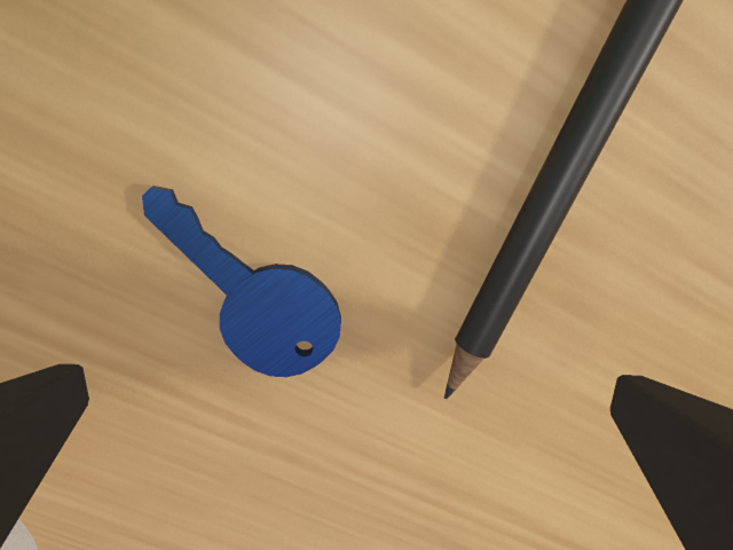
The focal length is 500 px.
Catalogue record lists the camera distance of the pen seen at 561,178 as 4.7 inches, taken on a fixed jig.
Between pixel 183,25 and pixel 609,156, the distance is 4.2 inches.
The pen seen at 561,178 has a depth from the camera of 4.7 inches.
